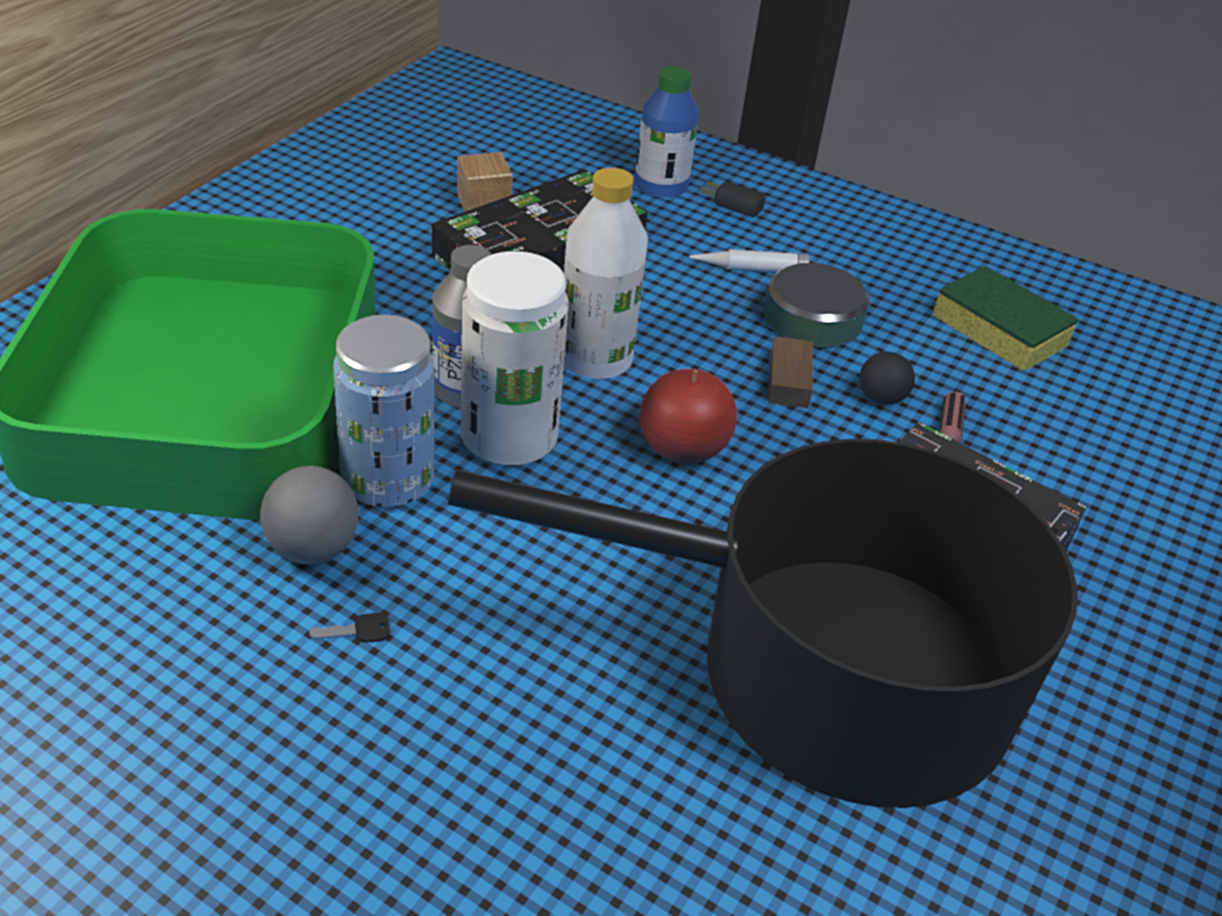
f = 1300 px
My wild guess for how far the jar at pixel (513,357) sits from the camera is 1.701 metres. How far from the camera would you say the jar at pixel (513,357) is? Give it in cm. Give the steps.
Real span ≈ 7.2 cm
Opposite edges: (461, 357), (563, 359)
Span in the image = sqrt((563 - 461)^2 + (359 - 357)^2) = 102 px
Depth = focal length * real span / span in the image = 1300 * 7.2 / 102 = 91.8 cm
